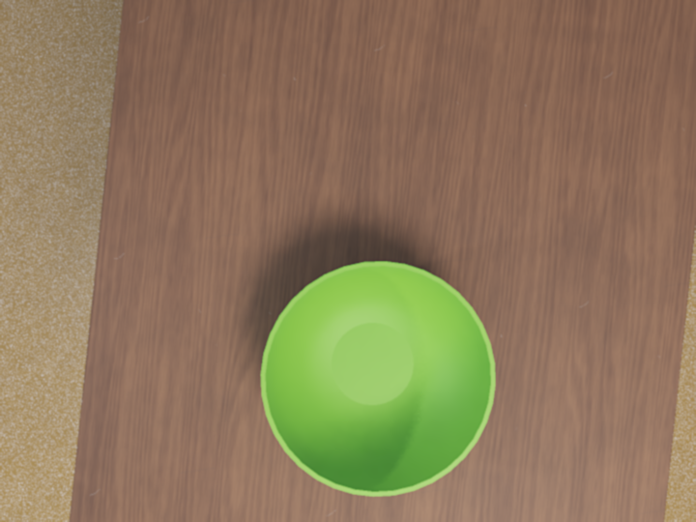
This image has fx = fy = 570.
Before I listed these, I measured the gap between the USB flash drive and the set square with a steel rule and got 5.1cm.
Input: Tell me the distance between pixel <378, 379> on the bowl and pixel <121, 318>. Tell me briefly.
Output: 22cm or so.
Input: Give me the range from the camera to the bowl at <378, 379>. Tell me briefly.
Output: Estimated at 47.5cm.
